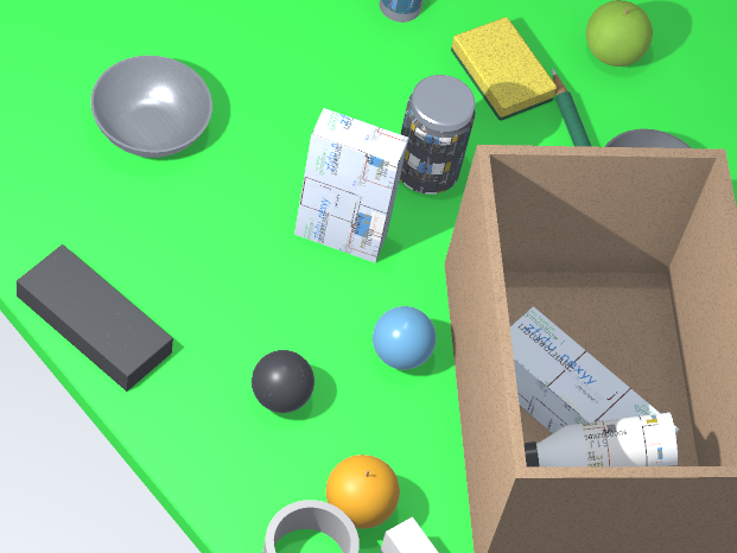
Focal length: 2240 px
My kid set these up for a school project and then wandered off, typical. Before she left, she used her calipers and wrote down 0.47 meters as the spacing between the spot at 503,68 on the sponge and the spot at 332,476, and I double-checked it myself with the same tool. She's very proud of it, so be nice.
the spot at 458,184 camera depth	2 meters.
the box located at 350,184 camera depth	1.87 meters.
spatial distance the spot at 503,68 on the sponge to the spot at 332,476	0.47 meters.
